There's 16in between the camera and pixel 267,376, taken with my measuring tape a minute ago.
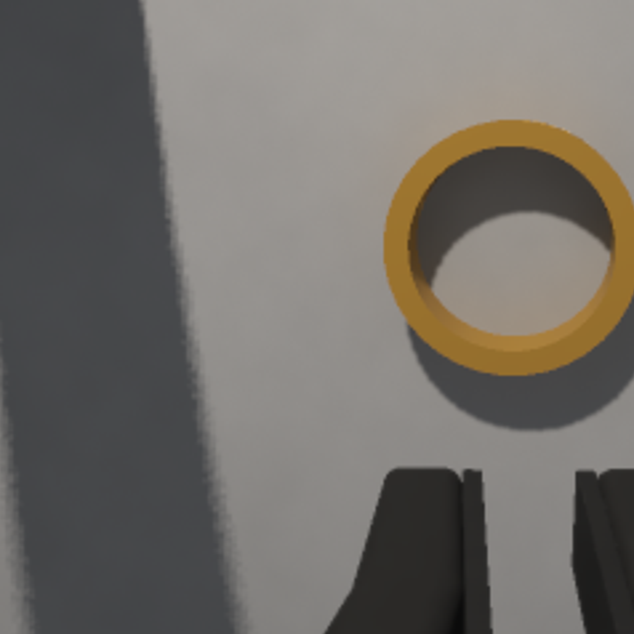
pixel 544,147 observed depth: 13.3in.
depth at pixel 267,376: 16in.
